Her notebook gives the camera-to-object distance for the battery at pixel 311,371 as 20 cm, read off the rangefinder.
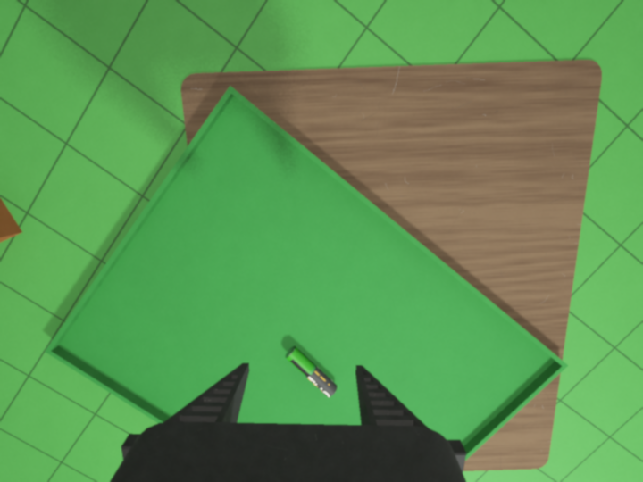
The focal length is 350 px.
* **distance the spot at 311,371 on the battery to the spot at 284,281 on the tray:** 5.4 cm
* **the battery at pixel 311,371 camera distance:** 20 cm
